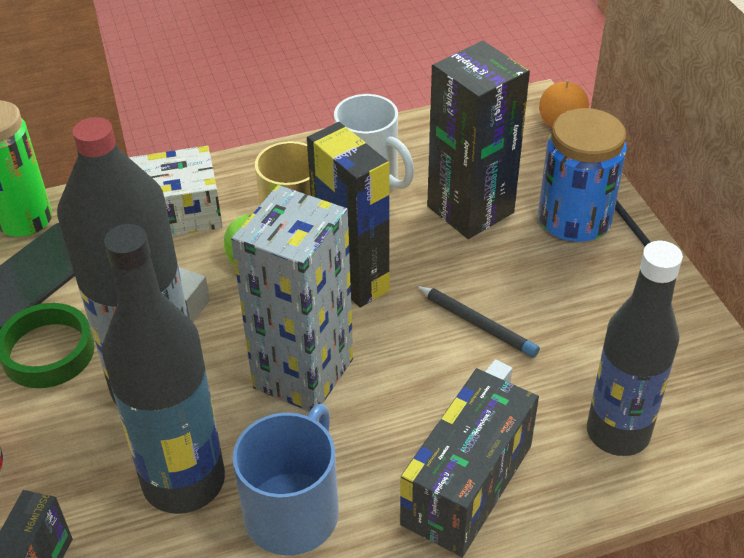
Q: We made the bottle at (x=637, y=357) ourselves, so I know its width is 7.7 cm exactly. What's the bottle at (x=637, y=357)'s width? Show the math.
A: Actual span ≈ 7.7 cm (given)
There's nothing to calculate: the width is 7.7 cm.
